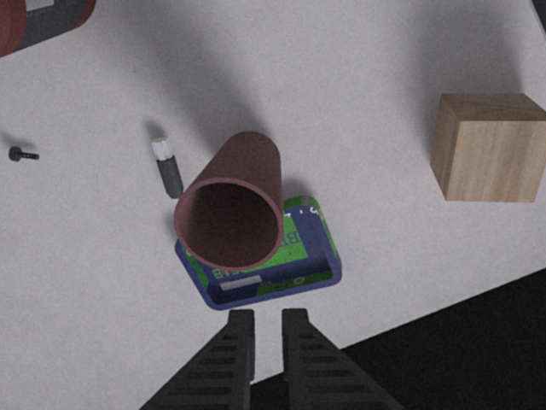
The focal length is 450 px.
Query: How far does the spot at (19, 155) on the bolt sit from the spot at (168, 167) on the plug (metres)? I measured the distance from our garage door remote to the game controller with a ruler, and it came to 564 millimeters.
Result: about 0.124 meters
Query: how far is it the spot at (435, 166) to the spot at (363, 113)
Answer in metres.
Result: about 0.063 meters
